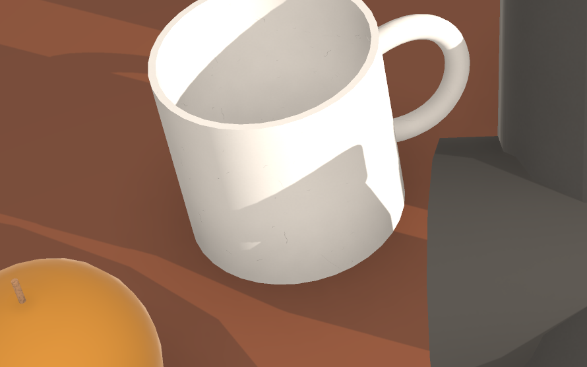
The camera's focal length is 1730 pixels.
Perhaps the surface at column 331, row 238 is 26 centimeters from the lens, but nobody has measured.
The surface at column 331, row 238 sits 67 centimeters from the camera.
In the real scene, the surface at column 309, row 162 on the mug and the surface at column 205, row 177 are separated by 4 centimeters, point to point.
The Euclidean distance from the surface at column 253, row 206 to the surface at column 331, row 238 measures 4 centimeters.
